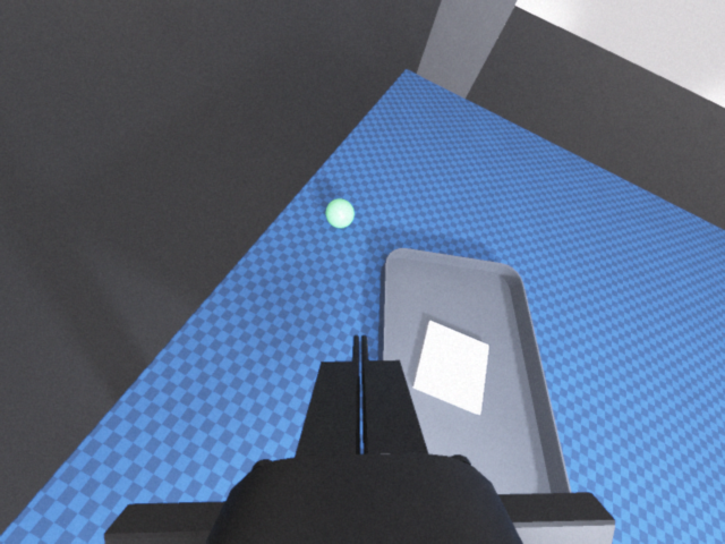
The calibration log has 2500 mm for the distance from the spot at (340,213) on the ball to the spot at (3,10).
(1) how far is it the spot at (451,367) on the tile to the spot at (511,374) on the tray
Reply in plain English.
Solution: Straight-line distance, the spot at (451,367) on the tile to the spot at (511,374) on the tray: 90 mm.
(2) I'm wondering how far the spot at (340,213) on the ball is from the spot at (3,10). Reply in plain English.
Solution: Measured in 3D, the distance from the spot at (340,213) on the ball to the spot at (3,10) is 2500 mm.
